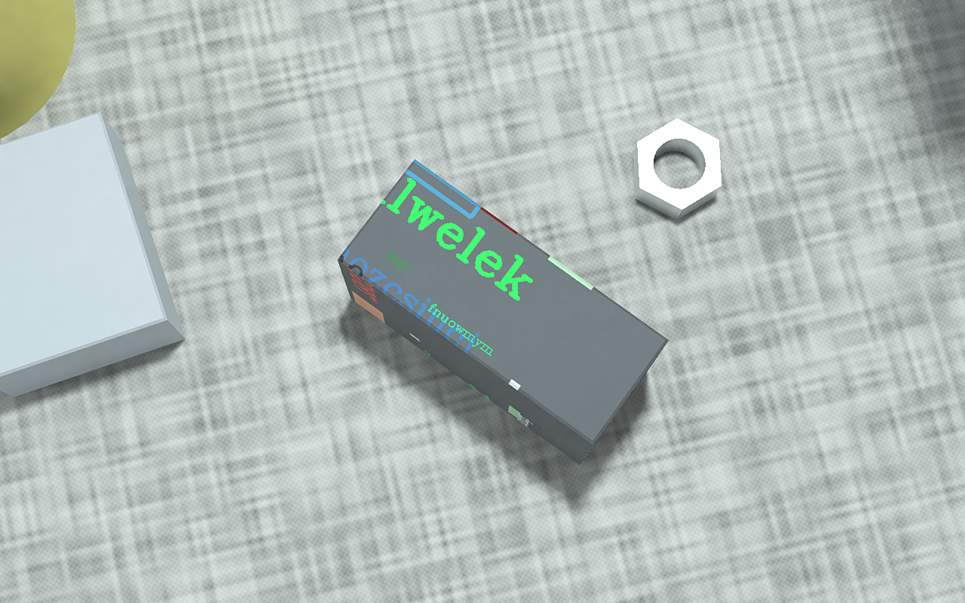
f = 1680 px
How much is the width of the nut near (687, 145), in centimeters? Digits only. 2.9
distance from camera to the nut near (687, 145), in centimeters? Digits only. 53.1
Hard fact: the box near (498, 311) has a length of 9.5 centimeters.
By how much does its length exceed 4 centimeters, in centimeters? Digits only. 5.5
